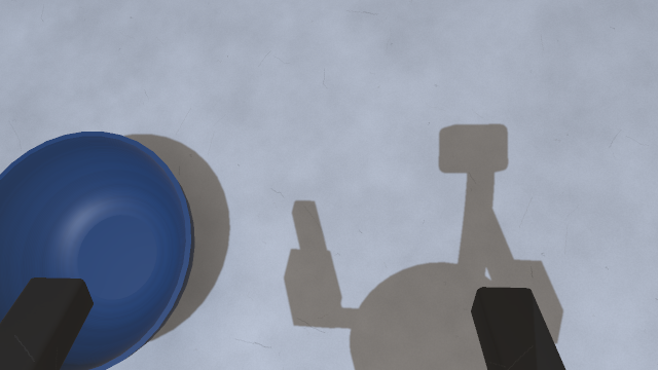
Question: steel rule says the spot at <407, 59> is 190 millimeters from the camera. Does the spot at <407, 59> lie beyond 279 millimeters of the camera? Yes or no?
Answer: no

